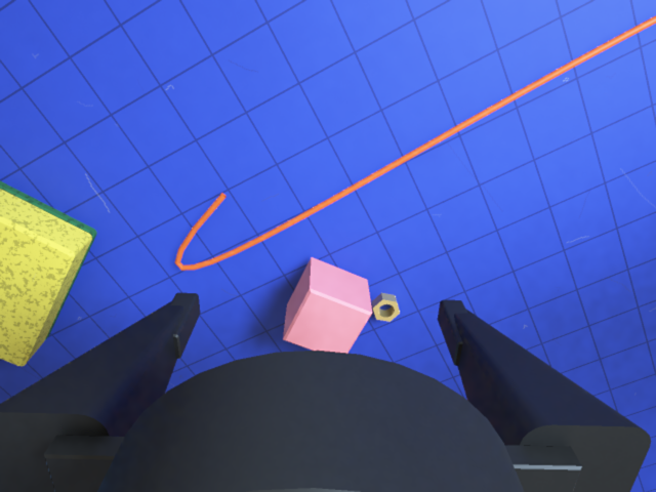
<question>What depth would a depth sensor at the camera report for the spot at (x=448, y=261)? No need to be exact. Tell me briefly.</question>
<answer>About 31 cm.</answer>
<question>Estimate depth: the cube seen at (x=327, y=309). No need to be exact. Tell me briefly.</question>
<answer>27 cm, roughly.</answer>
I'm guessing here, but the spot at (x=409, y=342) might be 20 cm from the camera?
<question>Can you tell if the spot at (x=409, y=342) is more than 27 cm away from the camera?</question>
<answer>Yes.</answer>
